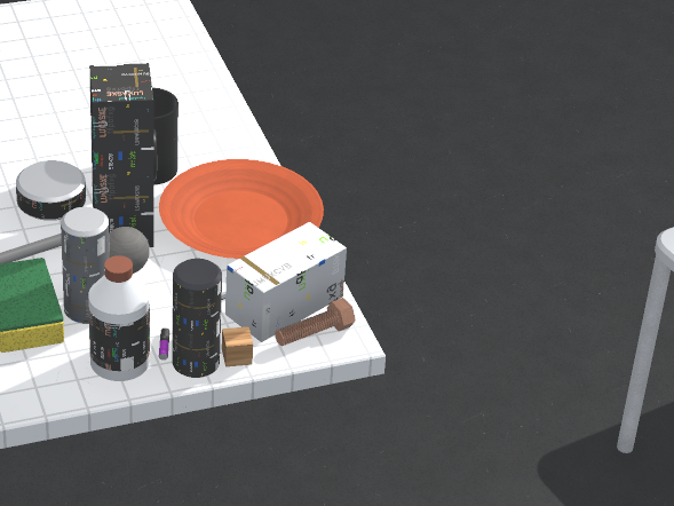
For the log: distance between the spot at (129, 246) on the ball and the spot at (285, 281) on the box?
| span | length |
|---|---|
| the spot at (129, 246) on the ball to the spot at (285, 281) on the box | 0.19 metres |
0.19 metres
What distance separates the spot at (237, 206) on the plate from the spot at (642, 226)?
1.6 metres
